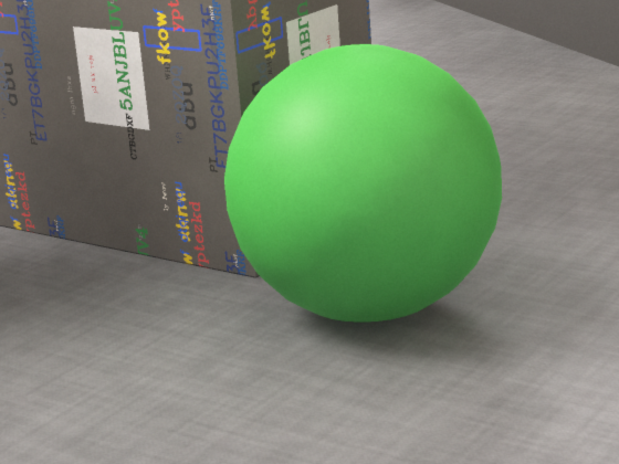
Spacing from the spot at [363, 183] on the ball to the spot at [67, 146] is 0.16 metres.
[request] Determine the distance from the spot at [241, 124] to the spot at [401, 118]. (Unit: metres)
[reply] 0.053
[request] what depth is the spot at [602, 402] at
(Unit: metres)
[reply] 0.375
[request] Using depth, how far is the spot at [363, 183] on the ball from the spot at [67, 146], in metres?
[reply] 0.16
